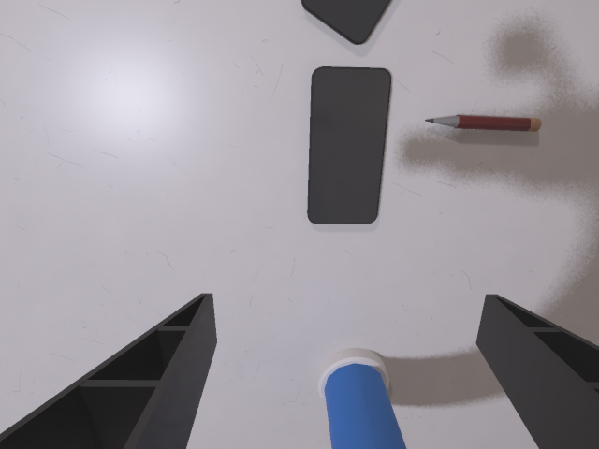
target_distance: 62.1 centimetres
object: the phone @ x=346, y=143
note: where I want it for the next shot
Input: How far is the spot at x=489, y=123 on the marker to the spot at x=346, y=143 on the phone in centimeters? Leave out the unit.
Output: 14
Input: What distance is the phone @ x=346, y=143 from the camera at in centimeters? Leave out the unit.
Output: 36.4
